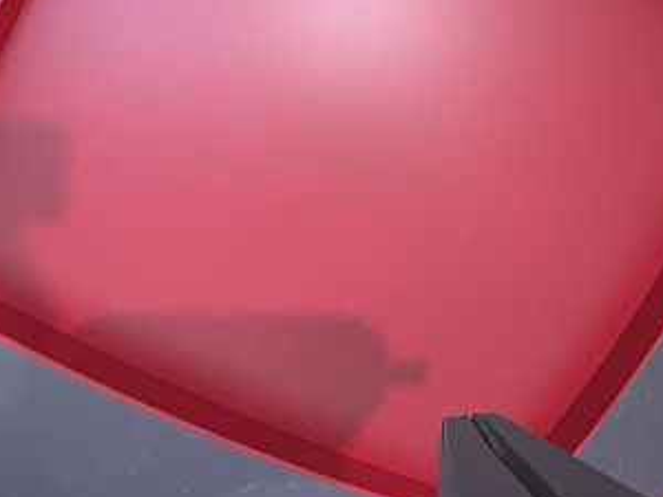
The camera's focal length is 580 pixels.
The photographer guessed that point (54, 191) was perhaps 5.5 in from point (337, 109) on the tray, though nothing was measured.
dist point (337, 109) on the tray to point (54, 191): 4.1 in.
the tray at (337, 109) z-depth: 7.6 in.
